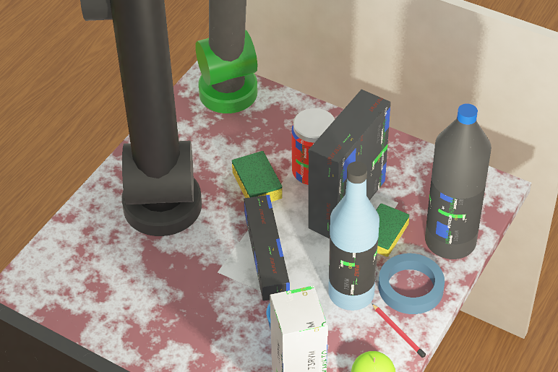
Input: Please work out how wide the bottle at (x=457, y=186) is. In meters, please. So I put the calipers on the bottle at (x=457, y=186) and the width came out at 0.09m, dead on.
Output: 0.09
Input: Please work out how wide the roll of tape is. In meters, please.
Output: 0.11
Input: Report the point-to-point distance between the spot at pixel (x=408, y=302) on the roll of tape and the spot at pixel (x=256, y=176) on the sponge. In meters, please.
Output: 0.38
